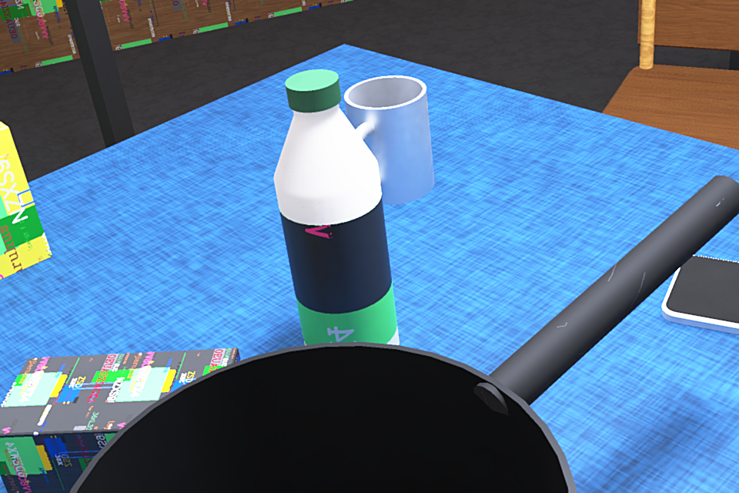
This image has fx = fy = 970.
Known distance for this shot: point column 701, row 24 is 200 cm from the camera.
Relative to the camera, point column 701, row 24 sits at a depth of 200 cm.
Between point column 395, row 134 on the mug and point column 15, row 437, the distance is 38.7 cm.
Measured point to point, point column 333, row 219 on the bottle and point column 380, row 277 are 5.7 cm apart.
